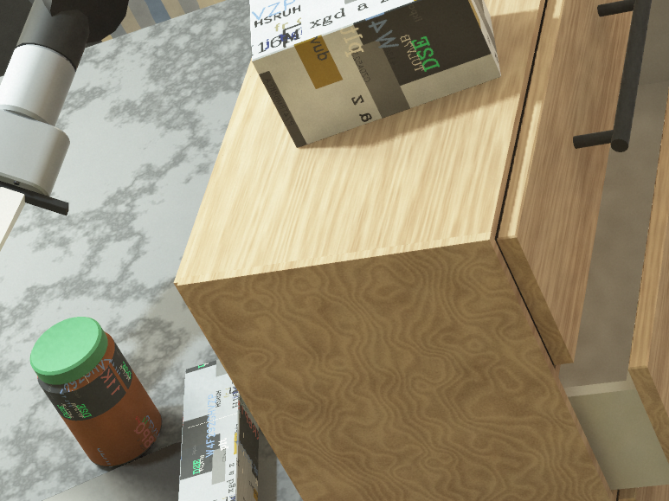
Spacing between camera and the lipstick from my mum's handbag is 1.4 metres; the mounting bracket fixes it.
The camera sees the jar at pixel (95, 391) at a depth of 1.7 metres.
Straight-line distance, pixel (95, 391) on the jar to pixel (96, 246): 0.3 metres.
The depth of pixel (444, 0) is 1.3 metres.
